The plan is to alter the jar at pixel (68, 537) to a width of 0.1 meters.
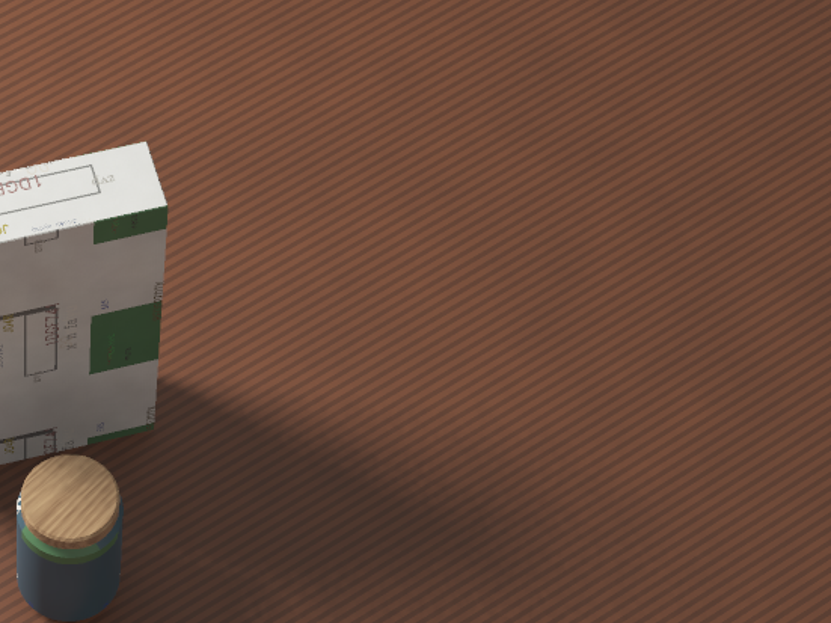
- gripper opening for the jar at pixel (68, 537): 0.07 meters.
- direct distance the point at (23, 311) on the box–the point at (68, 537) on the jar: 0.16 meters.
